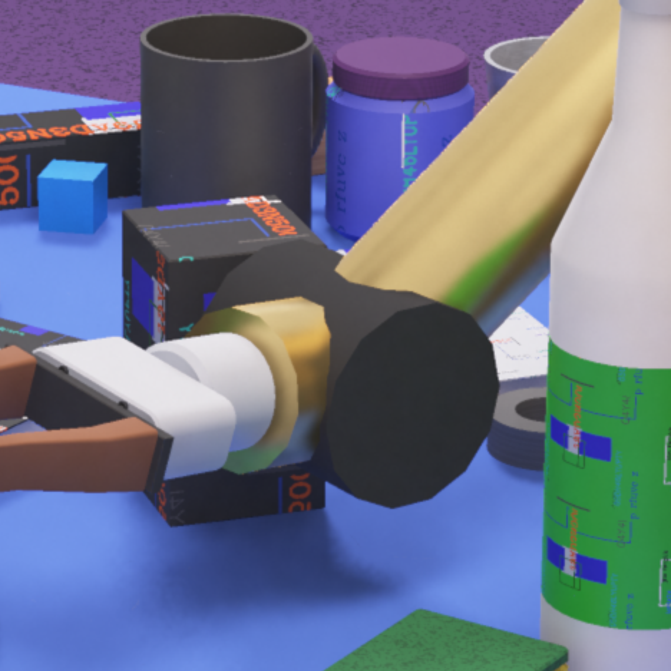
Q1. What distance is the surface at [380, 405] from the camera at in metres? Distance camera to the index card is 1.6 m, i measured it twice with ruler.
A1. About 1.71 m

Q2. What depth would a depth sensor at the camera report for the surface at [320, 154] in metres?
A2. About 2.29 m

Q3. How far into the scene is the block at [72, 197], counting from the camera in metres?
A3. About 2.19 m

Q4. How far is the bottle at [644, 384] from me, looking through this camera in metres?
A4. About 1.59 m

